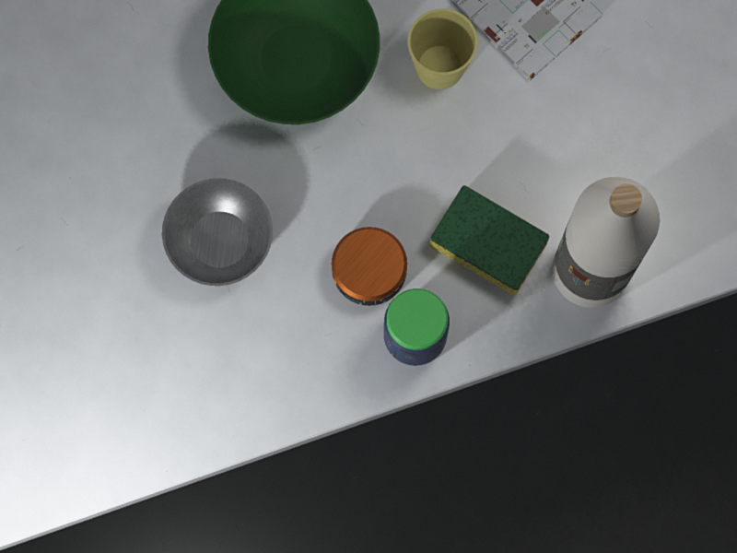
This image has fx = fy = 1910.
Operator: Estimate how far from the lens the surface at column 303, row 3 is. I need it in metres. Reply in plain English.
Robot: 2.23 m.
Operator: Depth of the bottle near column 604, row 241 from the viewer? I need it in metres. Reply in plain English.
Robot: 1.92 m, roughly.
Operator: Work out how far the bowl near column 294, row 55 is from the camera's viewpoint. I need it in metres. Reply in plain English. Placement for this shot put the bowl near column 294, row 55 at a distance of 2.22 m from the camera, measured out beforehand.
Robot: Using the given value, 2.22 m.
